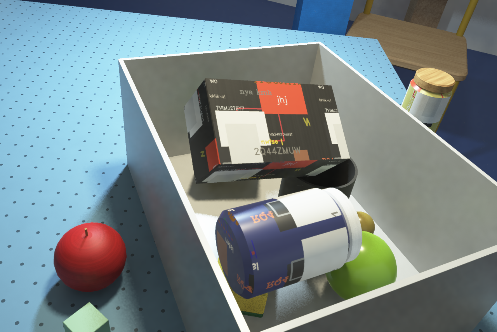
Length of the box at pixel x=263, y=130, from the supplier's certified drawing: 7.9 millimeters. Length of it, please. I think there's been a mix-up: it looks like 167 millimeters, not 7.9 millimeters.
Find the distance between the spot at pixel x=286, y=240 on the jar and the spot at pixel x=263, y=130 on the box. 112 millimeters.
